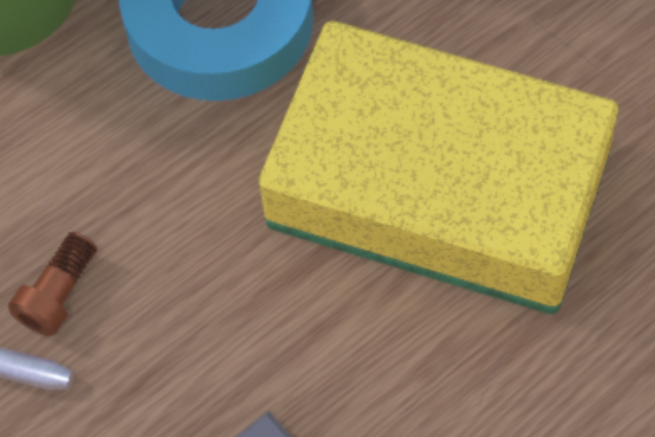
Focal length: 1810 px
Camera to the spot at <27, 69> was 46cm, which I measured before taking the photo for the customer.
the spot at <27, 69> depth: 46cm
